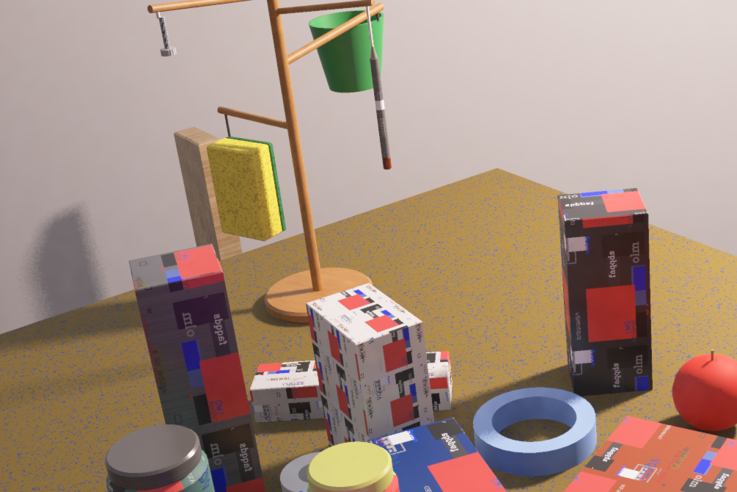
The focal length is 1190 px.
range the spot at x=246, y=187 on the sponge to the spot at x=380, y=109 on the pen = 20.1 centimeters
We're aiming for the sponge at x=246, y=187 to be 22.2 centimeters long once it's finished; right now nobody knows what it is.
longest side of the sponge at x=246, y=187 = 11.4 centimeters
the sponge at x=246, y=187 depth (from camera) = 131.3 centimeters
